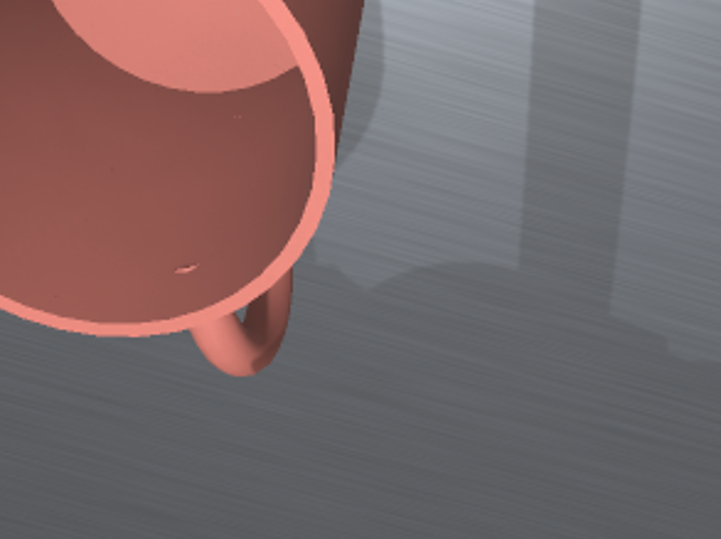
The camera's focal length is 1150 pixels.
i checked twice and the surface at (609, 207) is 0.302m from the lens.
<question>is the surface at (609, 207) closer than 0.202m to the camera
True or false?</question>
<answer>false</answer>
